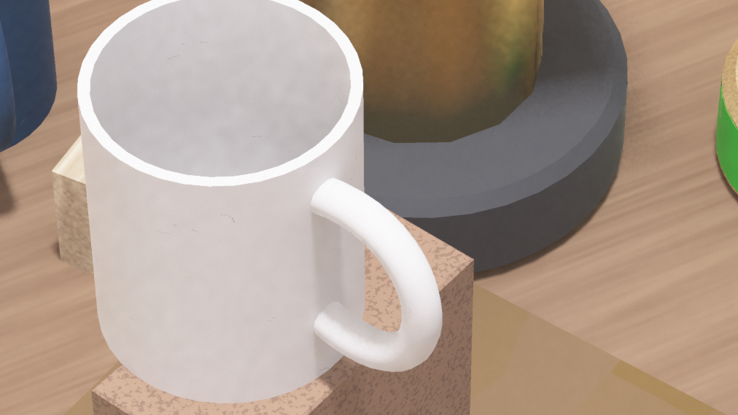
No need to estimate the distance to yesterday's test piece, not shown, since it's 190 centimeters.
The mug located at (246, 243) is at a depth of 83.5 centimeters.
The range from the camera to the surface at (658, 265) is 107.2 centimeters.
